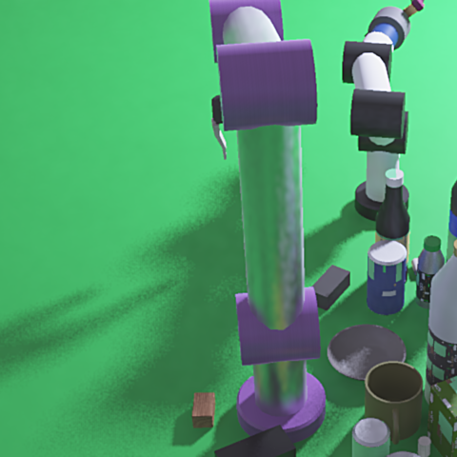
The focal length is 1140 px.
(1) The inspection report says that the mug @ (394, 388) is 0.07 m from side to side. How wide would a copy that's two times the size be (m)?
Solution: 0.14 m
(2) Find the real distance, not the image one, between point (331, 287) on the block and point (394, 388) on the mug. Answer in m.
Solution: ~0.21 m
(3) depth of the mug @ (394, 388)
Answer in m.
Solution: ~1.49 m
